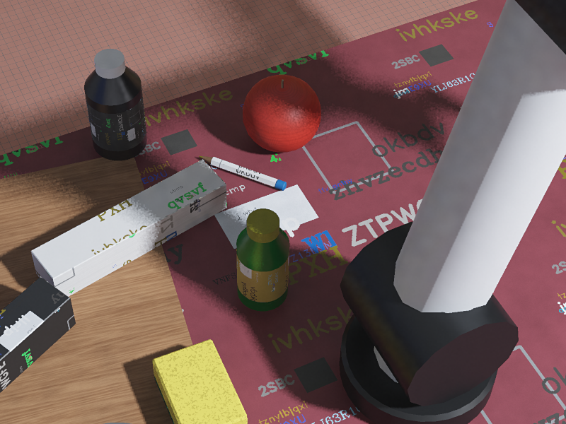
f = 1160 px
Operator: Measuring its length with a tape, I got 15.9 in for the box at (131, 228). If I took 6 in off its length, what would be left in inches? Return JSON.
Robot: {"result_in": 9.9}
